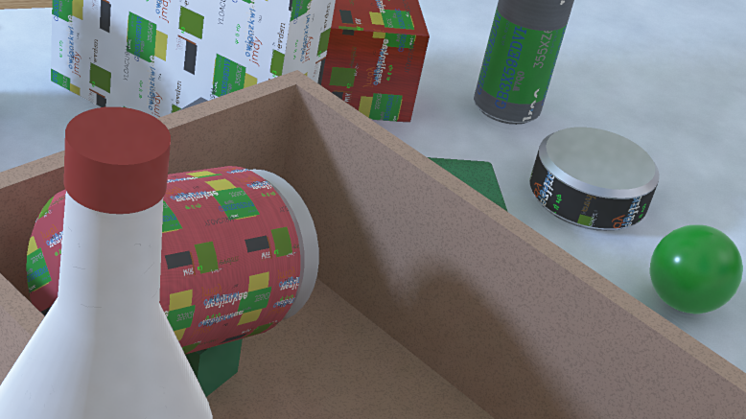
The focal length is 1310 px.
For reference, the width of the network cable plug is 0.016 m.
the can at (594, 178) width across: 0.083 m
